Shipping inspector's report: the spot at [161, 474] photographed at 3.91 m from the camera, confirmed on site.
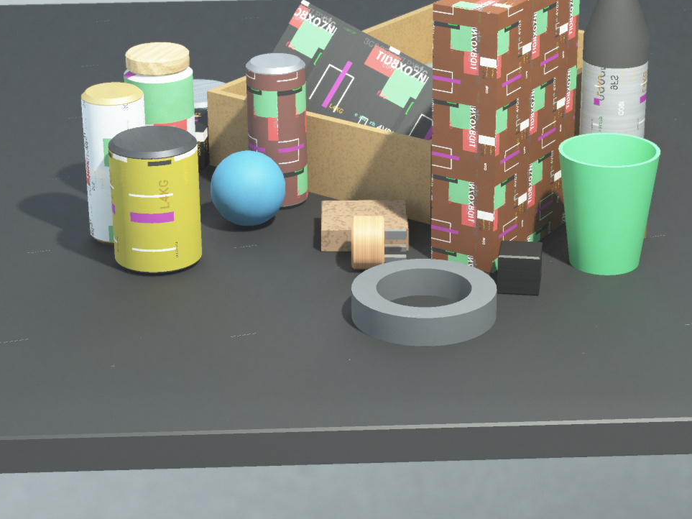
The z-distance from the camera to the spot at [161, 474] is 3.91 m.
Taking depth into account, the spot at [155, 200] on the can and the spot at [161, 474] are 1.85 m apart.
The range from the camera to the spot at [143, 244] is 2.16 m.
